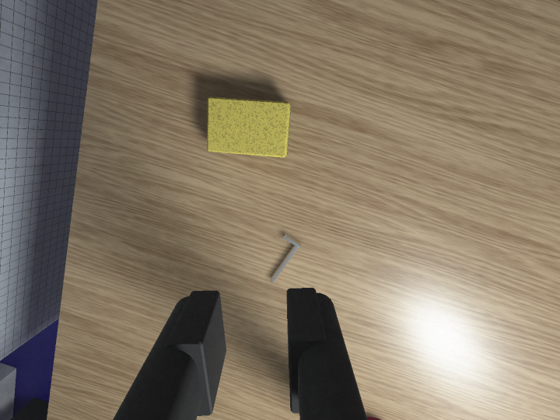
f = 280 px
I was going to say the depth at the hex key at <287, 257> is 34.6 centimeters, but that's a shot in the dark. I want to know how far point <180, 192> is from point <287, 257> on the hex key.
~17.7 centimeters
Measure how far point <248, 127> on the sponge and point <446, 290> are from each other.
~35.2 centimeters
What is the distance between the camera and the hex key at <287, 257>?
~39.4 centimeters
